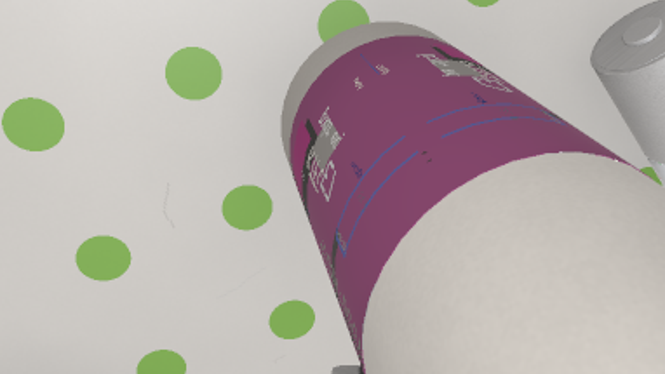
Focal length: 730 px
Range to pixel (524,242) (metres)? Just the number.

0.07

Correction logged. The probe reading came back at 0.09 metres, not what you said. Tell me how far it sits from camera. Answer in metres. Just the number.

0.09

